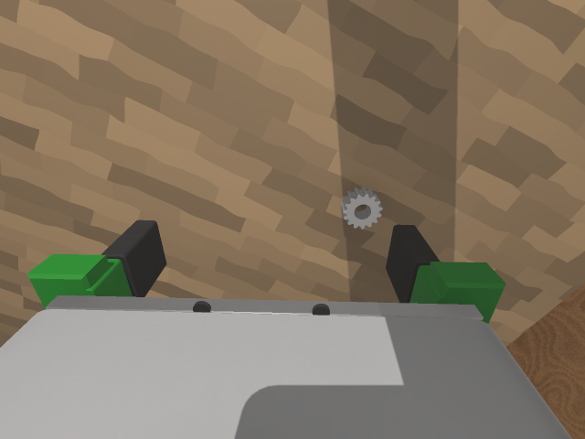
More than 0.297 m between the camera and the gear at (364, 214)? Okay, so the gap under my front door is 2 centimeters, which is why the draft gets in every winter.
No
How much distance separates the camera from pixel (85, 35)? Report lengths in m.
0.166 m
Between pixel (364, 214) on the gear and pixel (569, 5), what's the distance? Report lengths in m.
0.154 m
